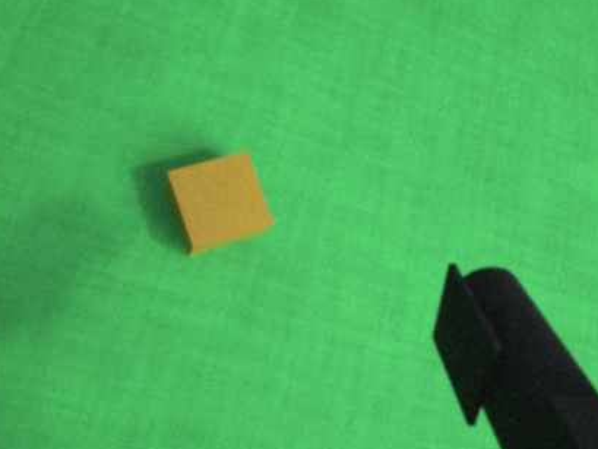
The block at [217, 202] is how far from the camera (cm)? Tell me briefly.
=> About 19.9 cm from the camera.
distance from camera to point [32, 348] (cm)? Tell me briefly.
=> Depth: 18.5 cm.
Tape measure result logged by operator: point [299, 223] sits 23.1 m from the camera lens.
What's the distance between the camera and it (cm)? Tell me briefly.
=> About 23.1 cm, going by the photo. Is 23.1 m a typo?
